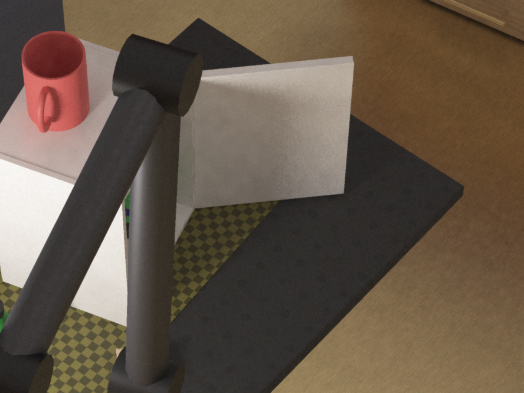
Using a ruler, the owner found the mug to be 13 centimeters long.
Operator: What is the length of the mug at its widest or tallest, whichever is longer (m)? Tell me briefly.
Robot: I'll go with the given 0.13 m.
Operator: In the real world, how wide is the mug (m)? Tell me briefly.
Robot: 0.08 m wide.
